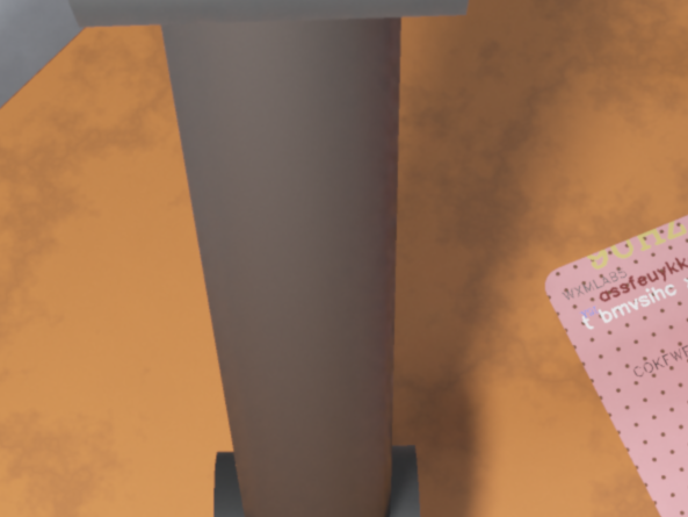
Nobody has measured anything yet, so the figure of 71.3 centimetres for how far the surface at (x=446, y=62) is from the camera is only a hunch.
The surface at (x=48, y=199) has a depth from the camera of 128.3 centimetres.
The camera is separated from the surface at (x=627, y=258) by 126.2 centimetres.
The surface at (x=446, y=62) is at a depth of 131.9 centimetres.
